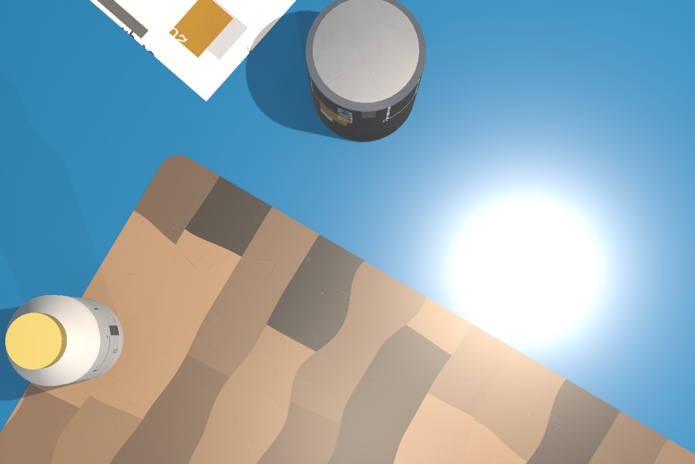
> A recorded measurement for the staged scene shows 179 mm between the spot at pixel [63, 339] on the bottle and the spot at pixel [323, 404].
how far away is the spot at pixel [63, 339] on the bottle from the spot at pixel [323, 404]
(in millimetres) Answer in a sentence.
You said it's 179 mm.
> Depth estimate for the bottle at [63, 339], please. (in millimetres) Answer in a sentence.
The depth is 653 mm.
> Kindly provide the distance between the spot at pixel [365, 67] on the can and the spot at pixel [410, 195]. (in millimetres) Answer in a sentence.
It comes to 132 mm.
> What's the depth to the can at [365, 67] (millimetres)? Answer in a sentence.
The depth is 664 mm.
